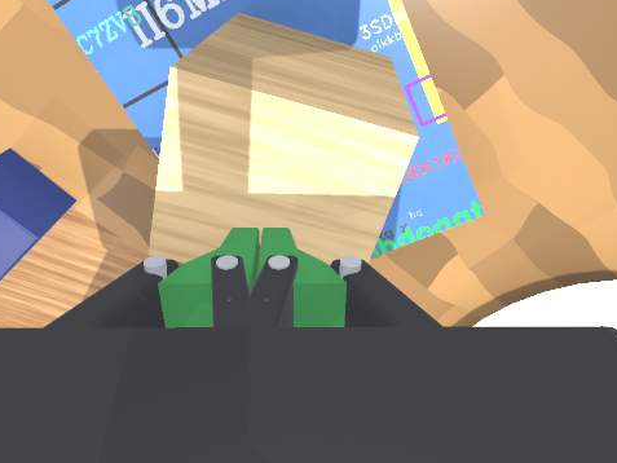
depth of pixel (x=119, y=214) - 0.28m
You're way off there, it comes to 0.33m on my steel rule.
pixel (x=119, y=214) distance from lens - 0.33m
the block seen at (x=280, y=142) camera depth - 0.15m
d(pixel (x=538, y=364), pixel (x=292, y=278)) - 0.06m
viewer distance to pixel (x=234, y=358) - 0.08m
